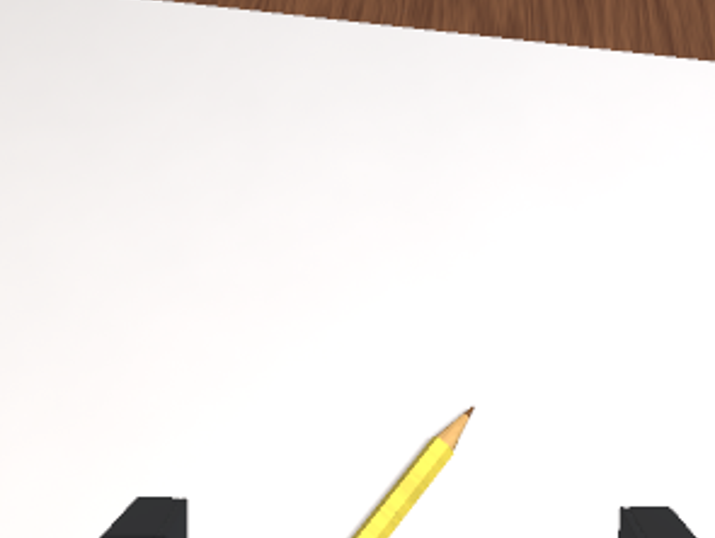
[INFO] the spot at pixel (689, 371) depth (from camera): 254 mm.
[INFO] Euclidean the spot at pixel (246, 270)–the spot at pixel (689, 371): 172 mm.
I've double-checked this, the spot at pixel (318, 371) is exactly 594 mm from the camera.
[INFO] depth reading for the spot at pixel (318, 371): 594 mm.
